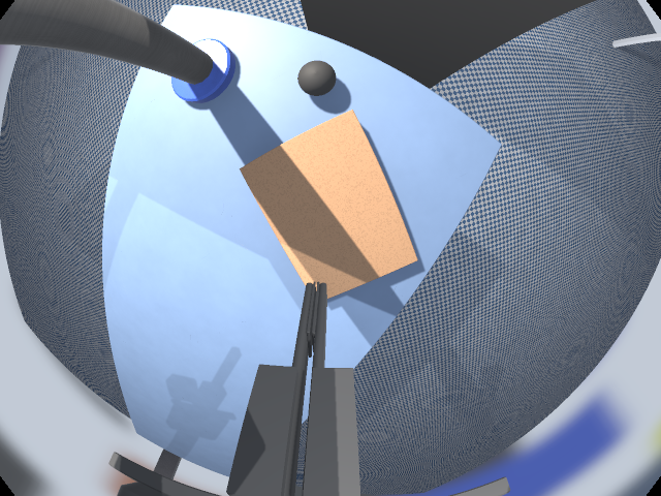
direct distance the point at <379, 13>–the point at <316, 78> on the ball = 56.4 centimeters
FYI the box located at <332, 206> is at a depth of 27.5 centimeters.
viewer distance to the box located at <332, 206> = 27.5 centimeters
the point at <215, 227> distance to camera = 32.1 centimeters
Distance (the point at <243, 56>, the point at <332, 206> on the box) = 22.9 centimeters
